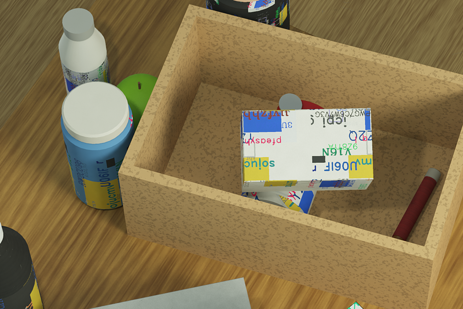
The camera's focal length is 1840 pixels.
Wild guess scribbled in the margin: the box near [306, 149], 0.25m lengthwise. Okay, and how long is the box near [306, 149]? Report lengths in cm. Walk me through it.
Distance ≈ 168.1 cm
Opposite edges: (240, 151), (372, 148)
Size in the image = √((372 - 240)² + (151 - 148)²) = 132 px
Actual size = distance · size in the image / focal length = 168.1 · 132 / 1840 = 12.1 cm
